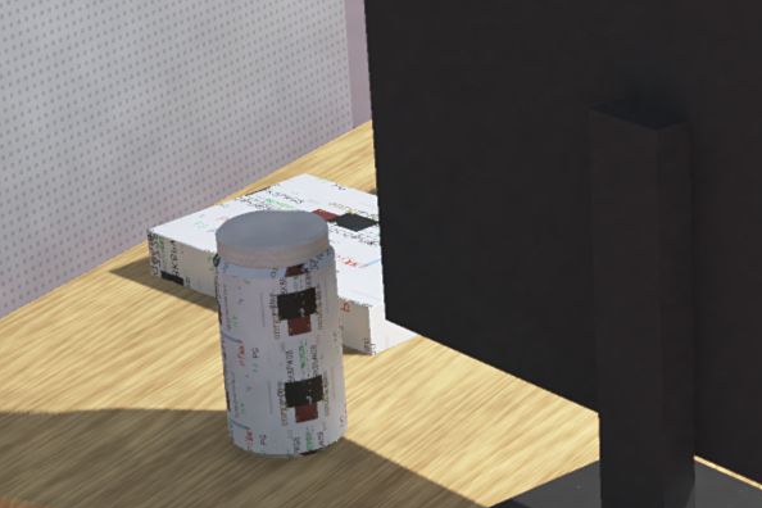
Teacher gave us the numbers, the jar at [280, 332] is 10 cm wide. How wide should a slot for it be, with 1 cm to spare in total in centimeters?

11

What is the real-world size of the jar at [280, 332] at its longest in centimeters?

21

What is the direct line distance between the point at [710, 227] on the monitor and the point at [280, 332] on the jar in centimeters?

45

